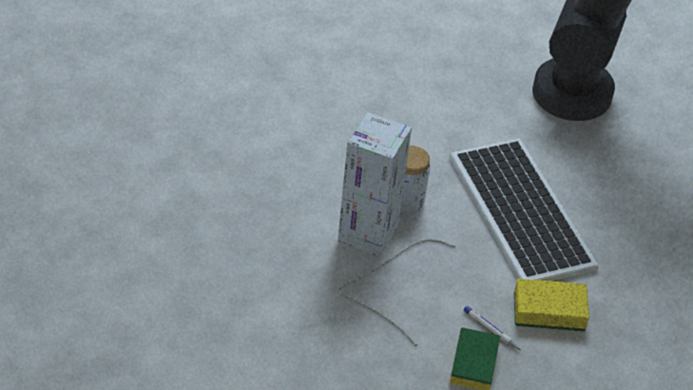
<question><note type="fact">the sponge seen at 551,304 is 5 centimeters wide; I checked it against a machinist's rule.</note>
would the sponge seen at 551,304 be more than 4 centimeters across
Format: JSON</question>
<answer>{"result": true}</answer>
